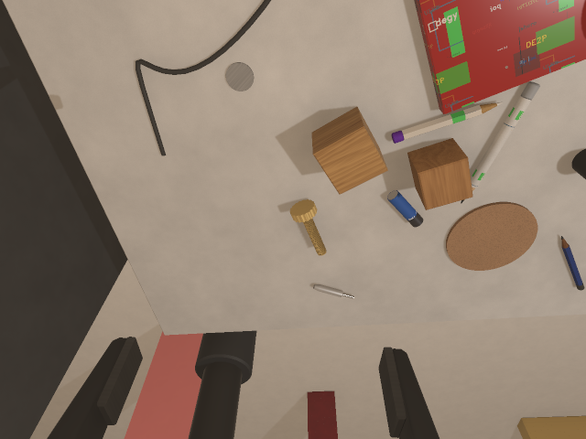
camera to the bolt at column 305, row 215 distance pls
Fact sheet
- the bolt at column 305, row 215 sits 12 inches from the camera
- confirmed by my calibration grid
Using the given value, 12 inches.
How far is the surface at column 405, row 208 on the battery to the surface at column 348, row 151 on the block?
Straight line: 3.5 inches.
